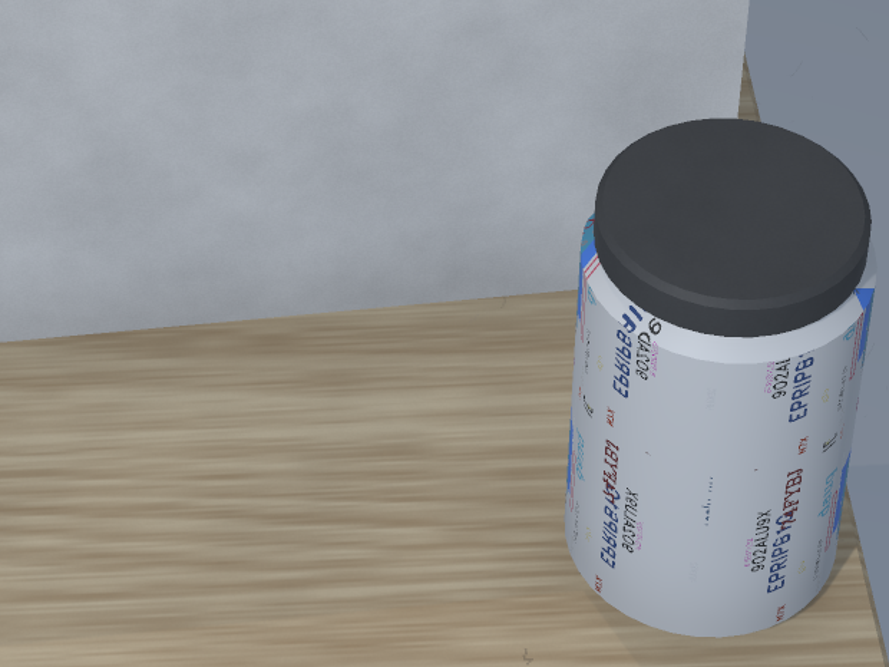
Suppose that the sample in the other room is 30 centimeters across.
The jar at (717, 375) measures 8.2 centimeters across.
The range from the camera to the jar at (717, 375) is 88.8 centimeters.
